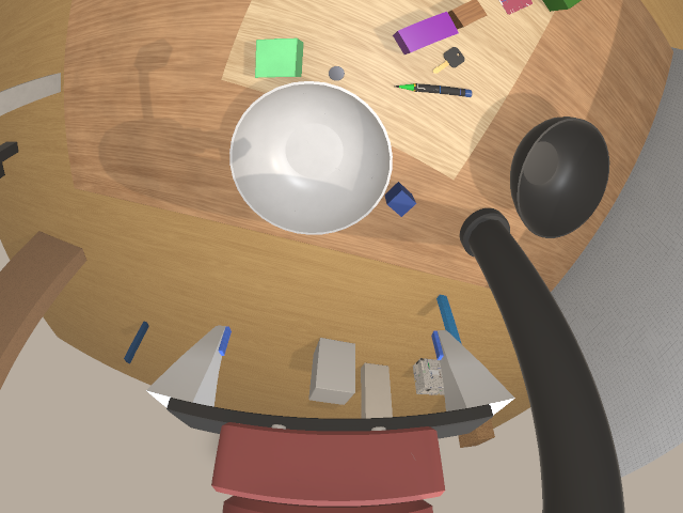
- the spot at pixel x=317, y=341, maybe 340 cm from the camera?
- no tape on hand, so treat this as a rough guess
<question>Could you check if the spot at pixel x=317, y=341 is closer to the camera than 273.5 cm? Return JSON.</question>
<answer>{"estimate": true}</answer>
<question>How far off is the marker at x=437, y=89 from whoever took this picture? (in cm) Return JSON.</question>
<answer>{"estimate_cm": 28}</answer>
